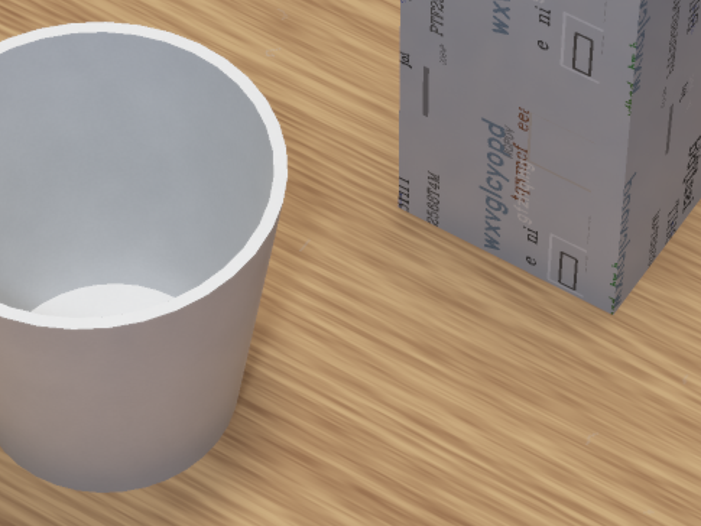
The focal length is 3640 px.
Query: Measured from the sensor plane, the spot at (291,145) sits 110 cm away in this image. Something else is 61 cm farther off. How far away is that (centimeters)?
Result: 171
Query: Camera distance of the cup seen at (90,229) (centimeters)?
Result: 104.7
